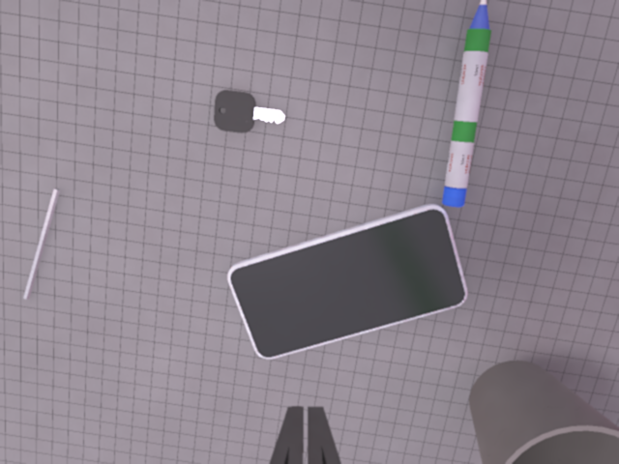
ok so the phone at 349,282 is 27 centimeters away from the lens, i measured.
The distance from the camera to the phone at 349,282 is 27 centimeters.
